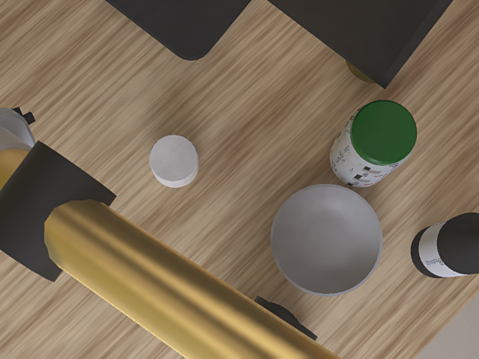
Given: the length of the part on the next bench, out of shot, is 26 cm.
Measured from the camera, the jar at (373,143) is 80.3 cm away.
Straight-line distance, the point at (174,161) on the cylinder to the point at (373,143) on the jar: 22.8 cm.
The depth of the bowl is 93.4 cm.
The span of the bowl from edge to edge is 12.4 cm.
